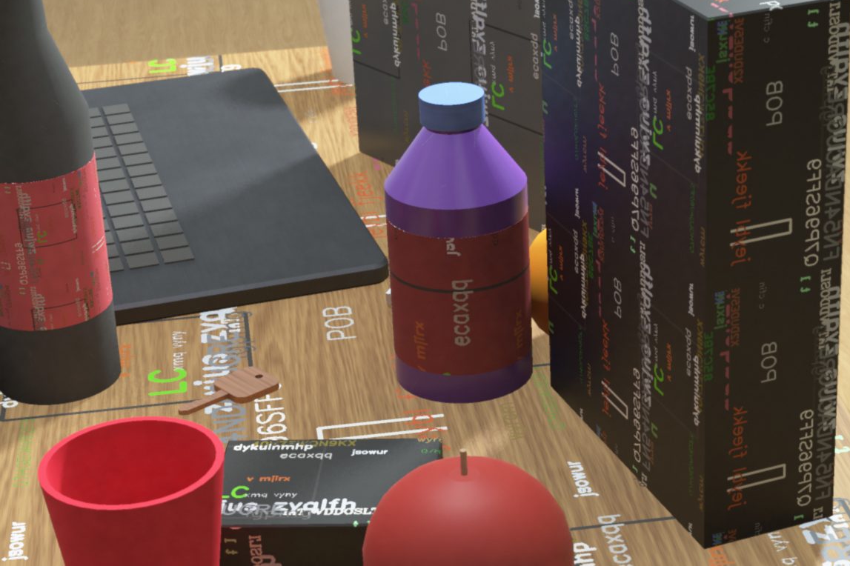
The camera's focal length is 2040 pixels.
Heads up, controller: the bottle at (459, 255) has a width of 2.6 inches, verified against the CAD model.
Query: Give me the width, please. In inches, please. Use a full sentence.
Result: For the bottle at (459, 255), the width is 2.6 inches.
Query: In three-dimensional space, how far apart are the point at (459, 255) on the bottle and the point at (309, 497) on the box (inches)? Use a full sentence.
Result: As the crow flies, the point at (459, 255) on the bottle to the point at (309, 497) on the box is 6 inches.
